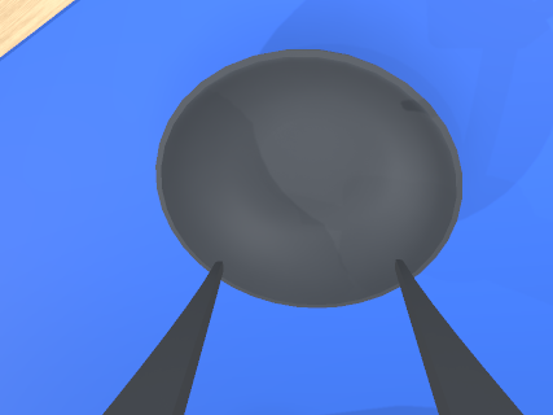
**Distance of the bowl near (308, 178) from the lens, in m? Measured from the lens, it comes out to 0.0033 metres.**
About 0.251 metres, going by the photo. Is 0.0033 metres a typo?

